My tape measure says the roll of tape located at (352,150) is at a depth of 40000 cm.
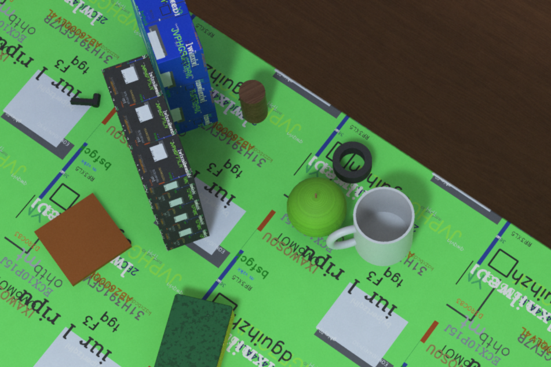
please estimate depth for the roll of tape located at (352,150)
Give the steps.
40000 cm can't be right, so I'll go by the picture.
Physical span ≈ 4.9 cm
Edges: (332, 162), (371, 162)
Apparent span = 371 − 332 = 39 px
Focal length ≈ 1590 px
Distance from the camera = focal length × physical span / apparent span = 1590 × 4.9 / 39 = 199.8 cm
